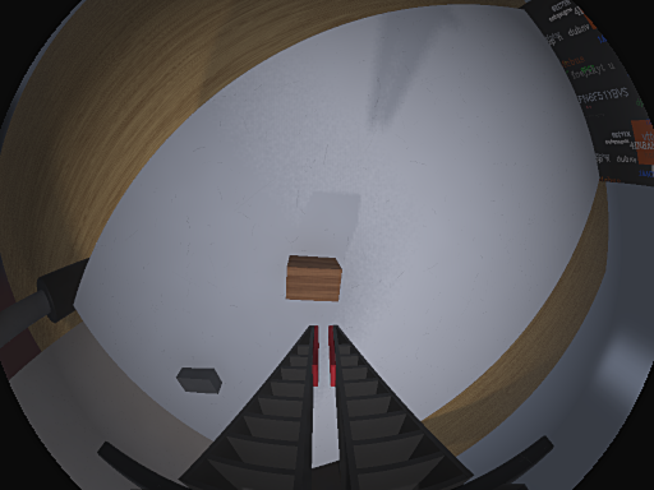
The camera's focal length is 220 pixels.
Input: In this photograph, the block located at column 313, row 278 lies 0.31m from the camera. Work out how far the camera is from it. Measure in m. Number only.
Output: 0.31
